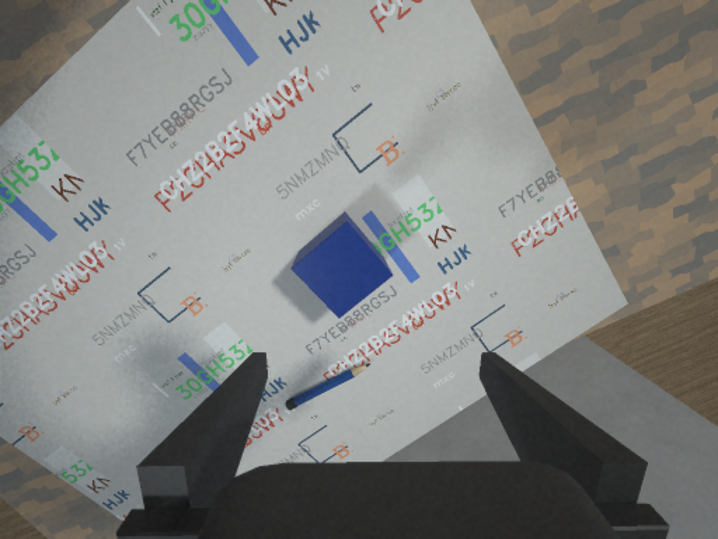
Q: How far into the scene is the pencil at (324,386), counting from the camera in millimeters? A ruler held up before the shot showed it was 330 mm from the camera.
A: 330
